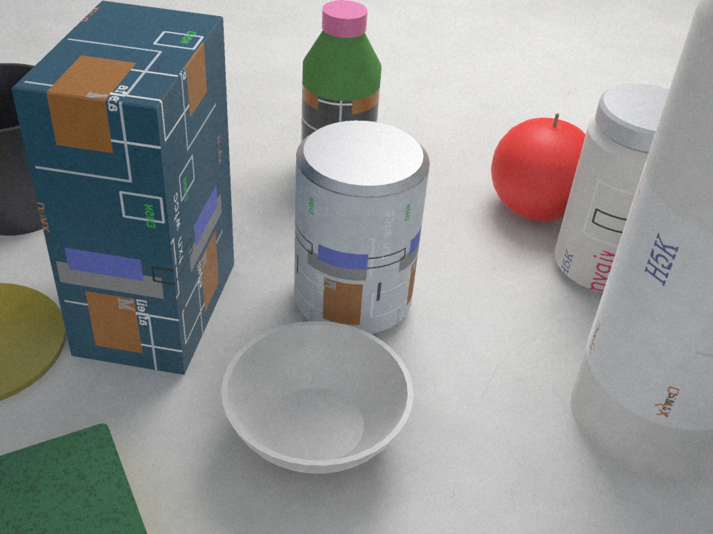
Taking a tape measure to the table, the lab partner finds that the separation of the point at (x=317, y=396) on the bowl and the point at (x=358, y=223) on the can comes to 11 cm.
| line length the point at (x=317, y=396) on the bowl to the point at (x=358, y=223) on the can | 11 cm |
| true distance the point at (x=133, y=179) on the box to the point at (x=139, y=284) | 7 cm |
